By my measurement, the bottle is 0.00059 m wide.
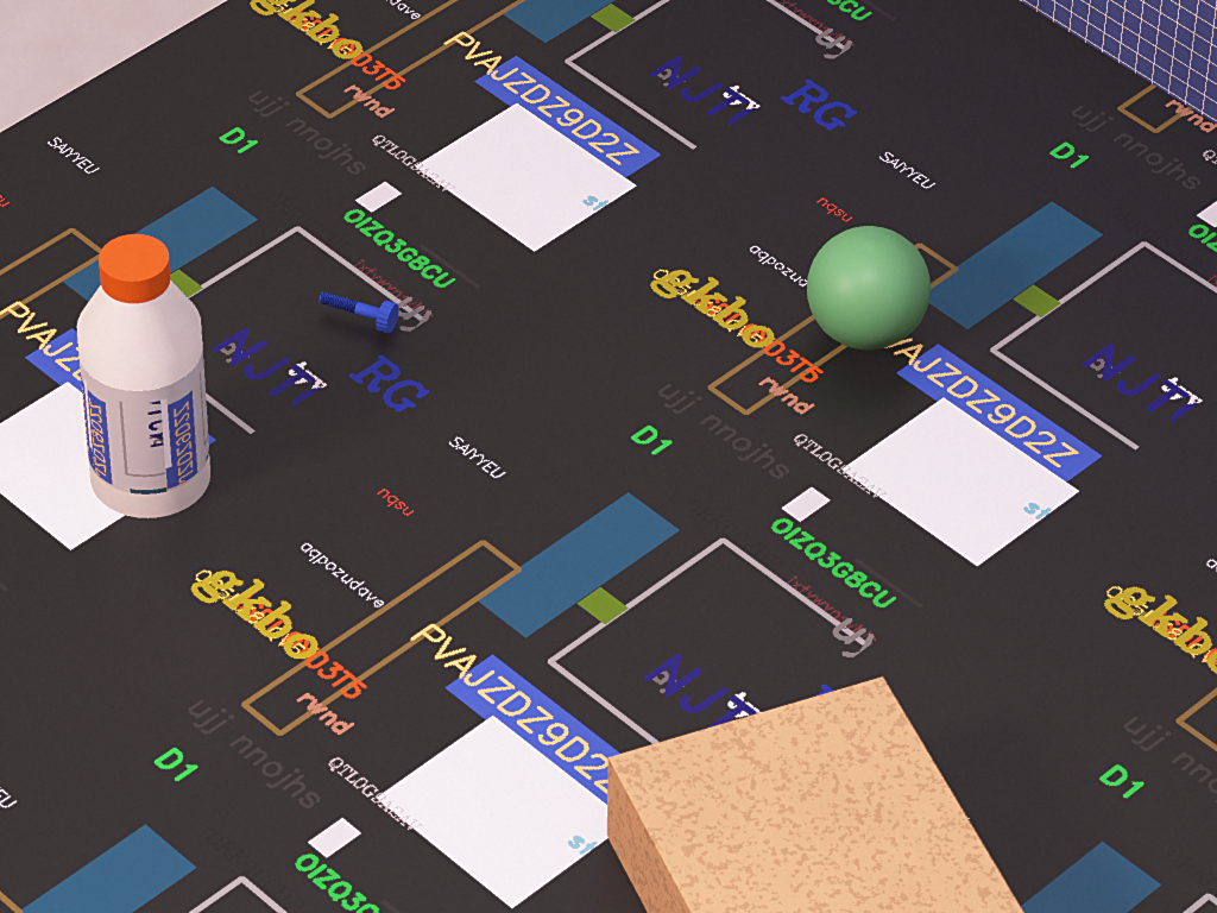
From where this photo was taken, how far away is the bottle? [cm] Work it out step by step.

0.00059 m can't be right, so I'll go by the picture.
Real size: about 5.3 cm
Endpoints: (81, 380), (204, 371)
Size in the image = sqrt((204 - 81)^2 + (380 - 371)^2) = 123 px
Focal length: about 4830 px
Distance from the camera = focal length * real size / size in the image = 4830 * 5.3 / 123 = 208.1 cm
